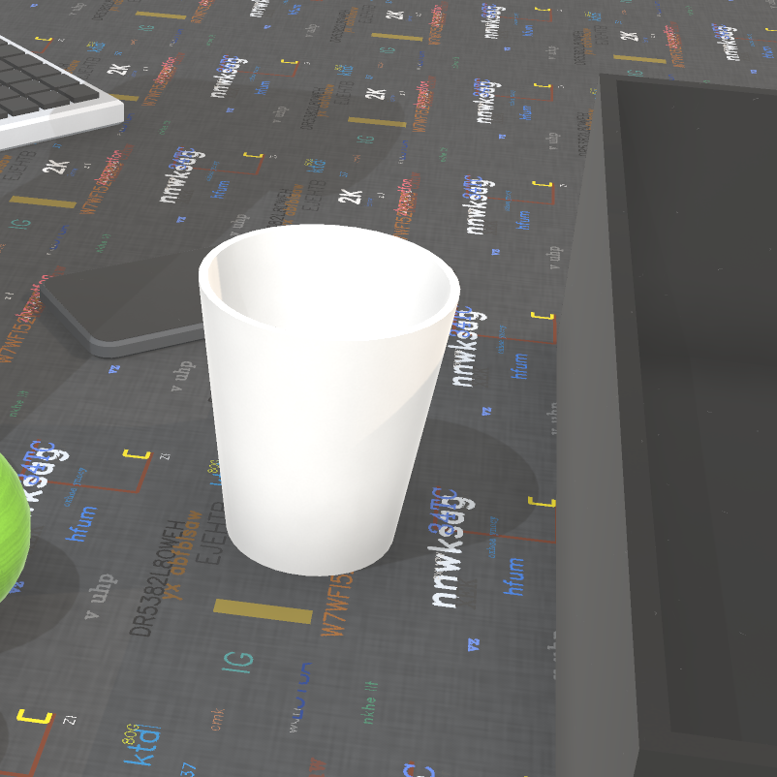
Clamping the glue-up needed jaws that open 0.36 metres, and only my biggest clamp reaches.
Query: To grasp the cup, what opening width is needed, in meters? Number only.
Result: 0.07
